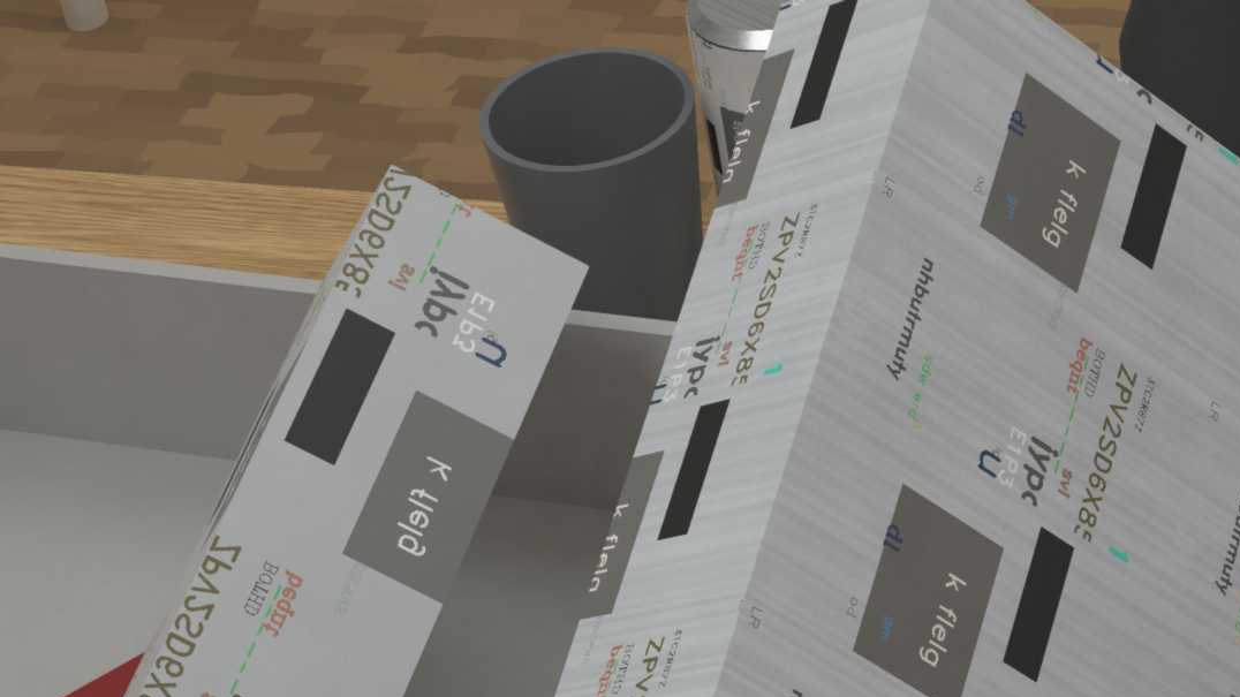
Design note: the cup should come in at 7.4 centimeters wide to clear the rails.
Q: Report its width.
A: 6 centimeters
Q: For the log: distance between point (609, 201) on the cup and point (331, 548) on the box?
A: 19.4 centimeters
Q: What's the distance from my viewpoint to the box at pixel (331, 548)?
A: 117.5 centimeters
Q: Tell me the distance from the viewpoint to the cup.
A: 132.5 centimeters
